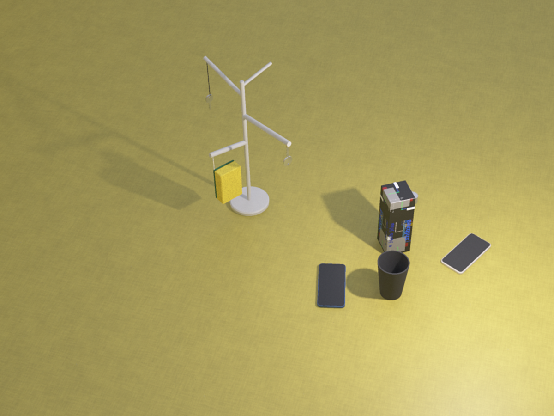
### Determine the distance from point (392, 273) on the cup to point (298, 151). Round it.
About 64 cm

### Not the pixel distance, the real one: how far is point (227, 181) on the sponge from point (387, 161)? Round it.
About 54 cm

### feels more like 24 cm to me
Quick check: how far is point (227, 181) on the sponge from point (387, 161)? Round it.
About 54 cm

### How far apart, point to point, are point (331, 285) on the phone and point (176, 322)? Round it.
About 40 cm

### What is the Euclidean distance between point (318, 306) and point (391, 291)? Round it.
About 19 cm

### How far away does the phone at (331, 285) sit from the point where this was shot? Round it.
About 234 cm

